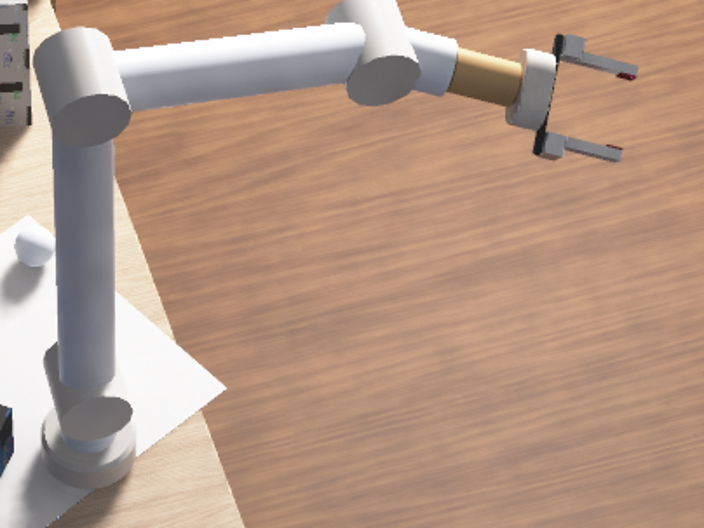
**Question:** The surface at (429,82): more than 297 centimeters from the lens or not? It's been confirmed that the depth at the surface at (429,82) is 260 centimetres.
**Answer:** no

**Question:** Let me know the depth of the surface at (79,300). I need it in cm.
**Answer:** 261 centimeters

